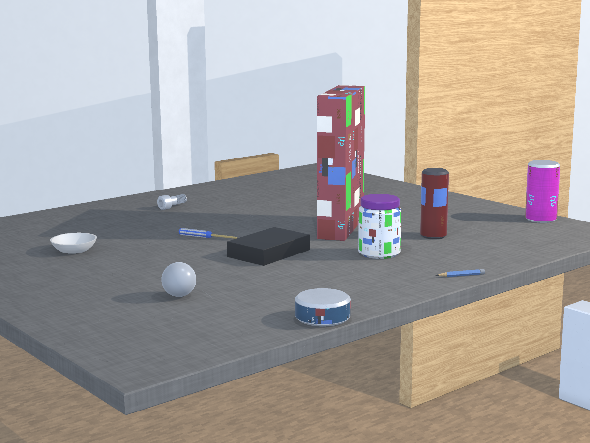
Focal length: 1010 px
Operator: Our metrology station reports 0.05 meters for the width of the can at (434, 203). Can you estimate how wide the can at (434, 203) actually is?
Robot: 0.05 meters
